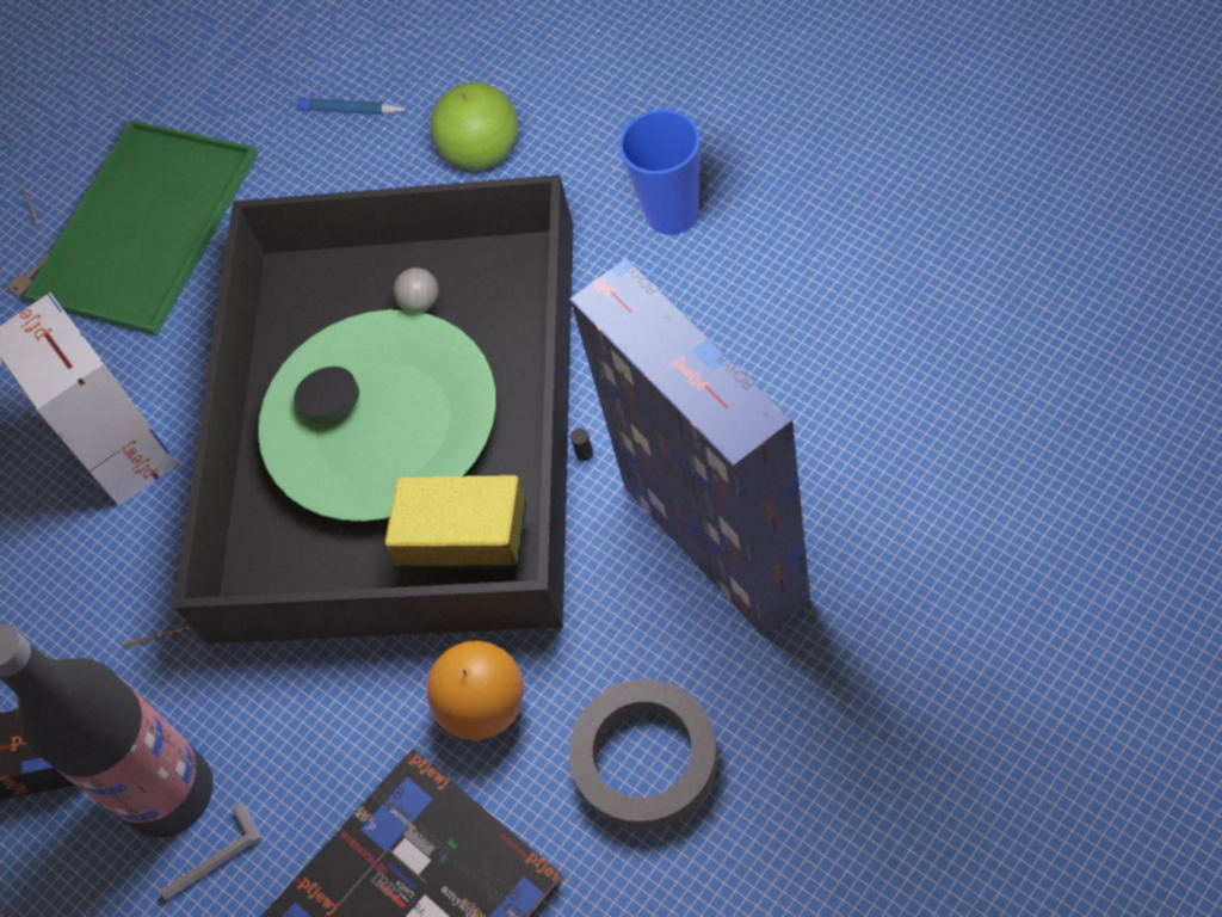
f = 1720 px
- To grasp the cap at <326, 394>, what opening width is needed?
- About 5.5 cm.
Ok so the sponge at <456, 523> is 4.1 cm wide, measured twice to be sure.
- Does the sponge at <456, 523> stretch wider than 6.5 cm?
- No.
